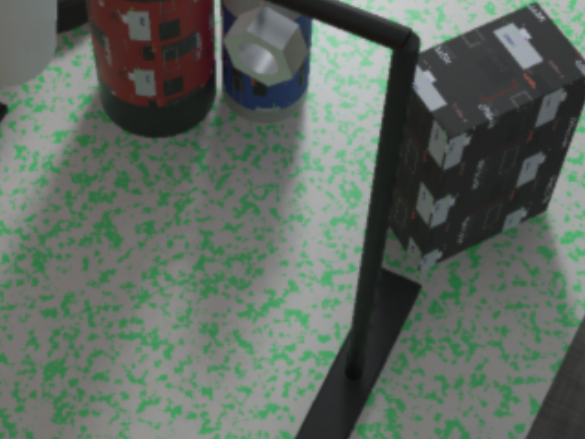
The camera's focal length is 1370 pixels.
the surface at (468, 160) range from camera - 0.85 m.
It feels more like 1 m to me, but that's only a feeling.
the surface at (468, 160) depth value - 0.85 m.
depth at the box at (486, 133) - 0.83 m.
